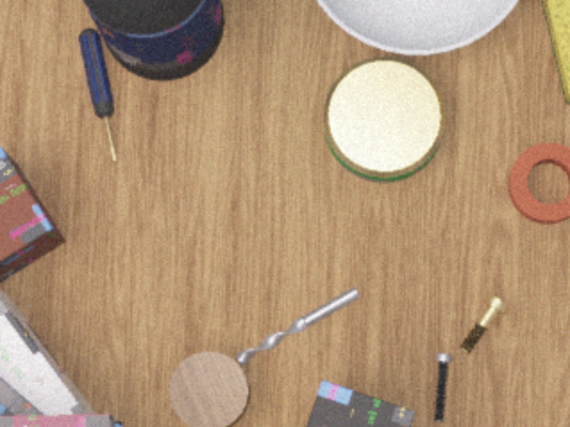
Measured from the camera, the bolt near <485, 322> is 1.5 meters away.
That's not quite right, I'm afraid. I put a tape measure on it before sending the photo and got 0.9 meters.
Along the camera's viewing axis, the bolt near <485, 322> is 0.9 meters out.
